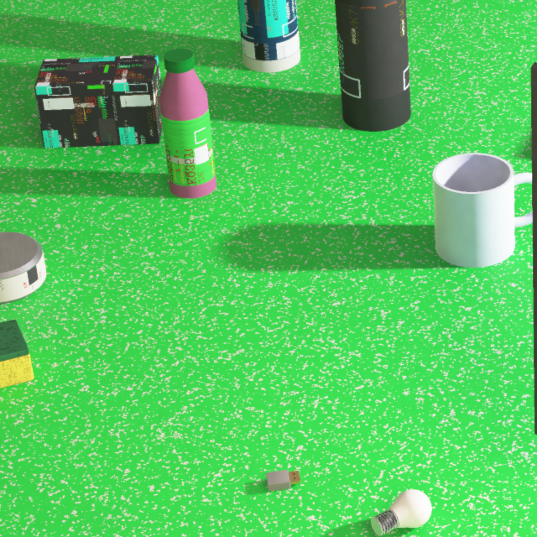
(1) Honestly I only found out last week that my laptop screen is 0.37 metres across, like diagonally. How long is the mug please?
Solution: 0.11 metres.
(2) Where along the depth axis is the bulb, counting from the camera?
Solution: 1.67 metres.
